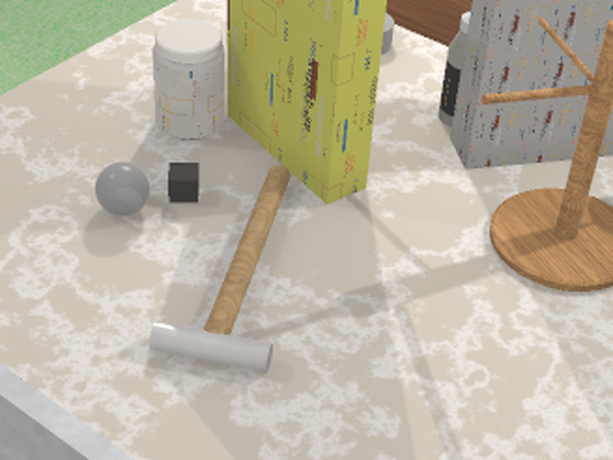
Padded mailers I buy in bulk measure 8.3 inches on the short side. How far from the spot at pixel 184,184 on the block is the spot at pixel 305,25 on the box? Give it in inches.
8.3
